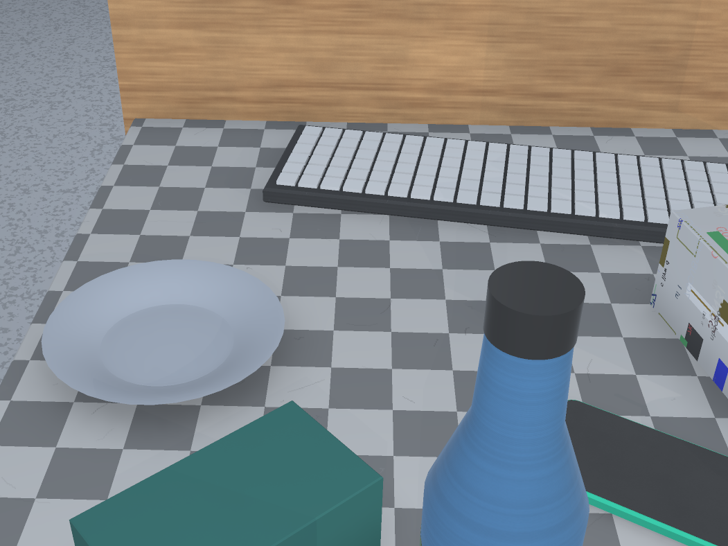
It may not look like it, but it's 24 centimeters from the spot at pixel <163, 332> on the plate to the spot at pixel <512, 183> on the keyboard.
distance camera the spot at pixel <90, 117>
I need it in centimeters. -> It's 190.2 centimeters away.
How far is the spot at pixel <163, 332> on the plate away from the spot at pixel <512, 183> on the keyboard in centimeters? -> From what you told me, 24 centimeters.
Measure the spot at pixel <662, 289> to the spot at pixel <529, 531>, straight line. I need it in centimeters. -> It comes to 28.3 centimeters.
